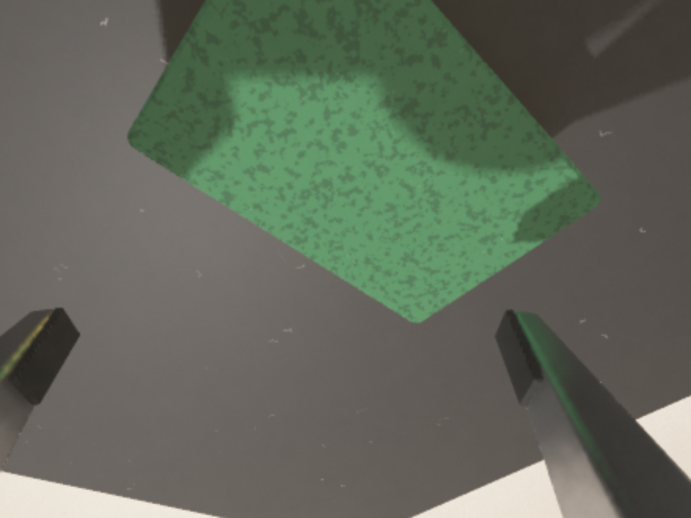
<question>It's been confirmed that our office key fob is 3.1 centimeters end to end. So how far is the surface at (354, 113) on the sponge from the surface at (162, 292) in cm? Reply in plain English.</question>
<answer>I'd say 11.9 cm.</answer>
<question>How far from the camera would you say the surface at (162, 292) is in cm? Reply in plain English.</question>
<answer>It's about 16.1 cm away.</answer>
